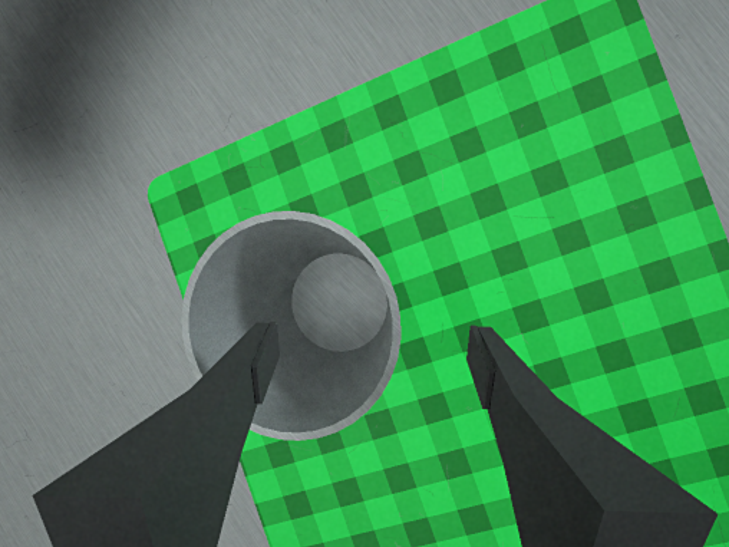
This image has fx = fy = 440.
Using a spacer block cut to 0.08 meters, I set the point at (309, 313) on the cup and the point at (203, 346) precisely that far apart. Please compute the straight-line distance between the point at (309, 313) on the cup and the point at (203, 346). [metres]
0.08 m.

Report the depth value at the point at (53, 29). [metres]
0.285 m.

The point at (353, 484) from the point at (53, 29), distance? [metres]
0.346 m.

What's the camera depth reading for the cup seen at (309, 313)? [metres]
0.255 m.

